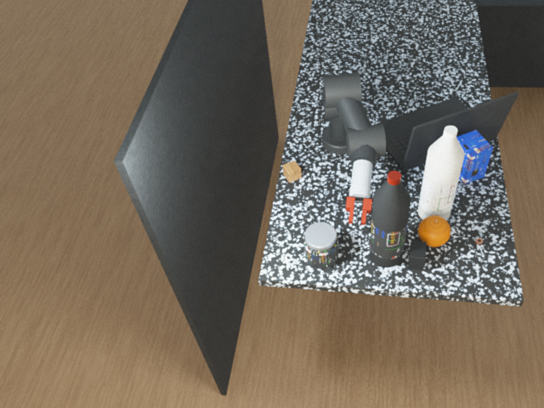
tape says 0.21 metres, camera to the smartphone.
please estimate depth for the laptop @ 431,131 About 1.499 metres.
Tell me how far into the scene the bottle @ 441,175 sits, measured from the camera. About 1.353 metres.
